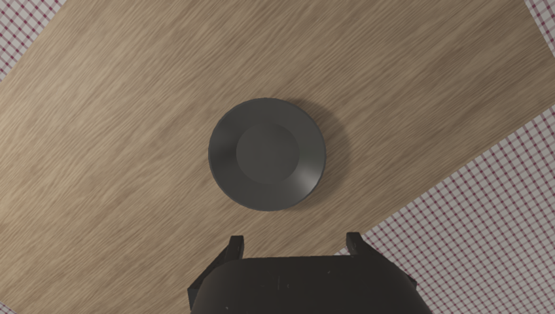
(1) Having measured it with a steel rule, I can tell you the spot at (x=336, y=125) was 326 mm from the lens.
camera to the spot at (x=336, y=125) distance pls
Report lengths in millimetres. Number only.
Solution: 326
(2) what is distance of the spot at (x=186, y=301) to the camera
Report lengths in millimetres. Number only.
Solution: 410
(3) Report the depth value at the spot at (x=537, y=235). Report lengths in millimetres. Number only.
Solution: 1054
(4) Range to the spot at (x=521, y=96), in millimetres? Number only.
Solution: 311
